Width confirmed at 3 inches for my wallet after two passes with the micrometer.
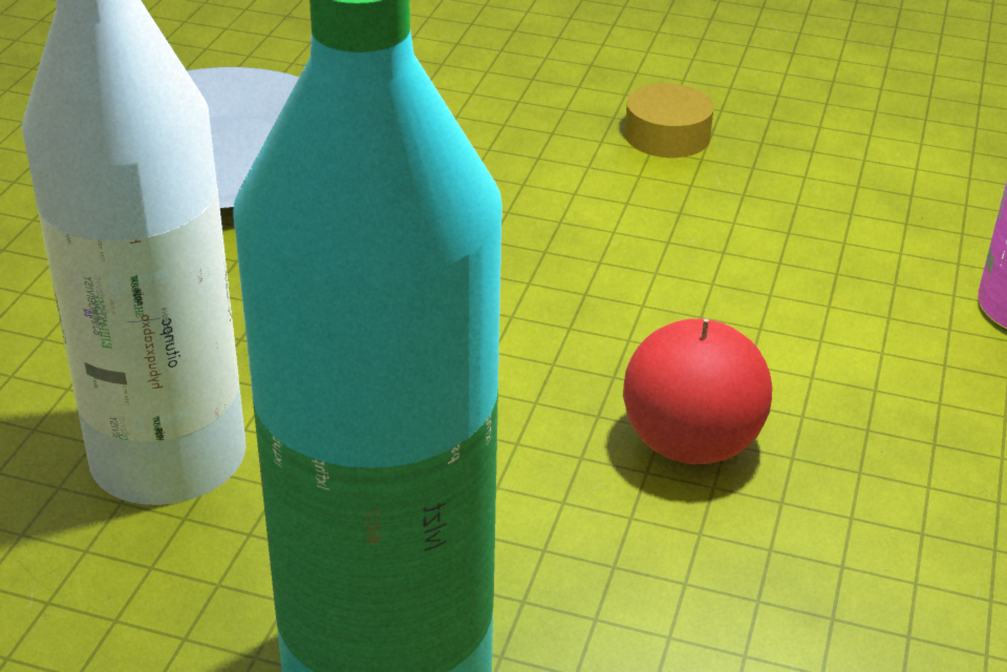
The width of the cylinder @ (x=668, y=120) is 2 inches.
